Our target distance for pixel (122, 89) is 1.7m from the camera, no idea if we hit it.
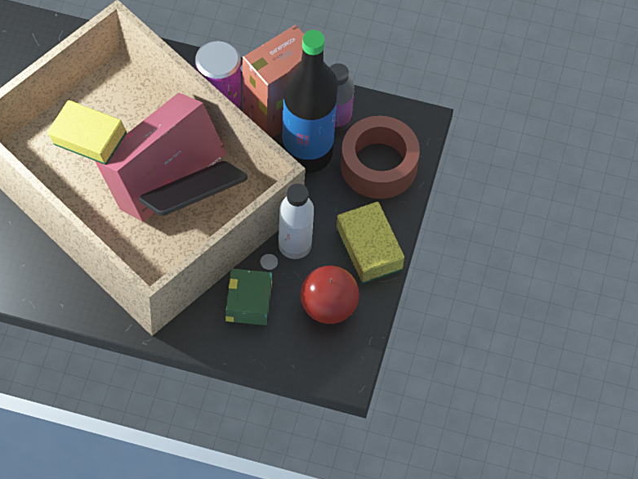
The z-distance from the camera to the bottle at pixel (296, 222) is 3.18m.
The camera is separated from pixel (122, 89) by 3.4m.
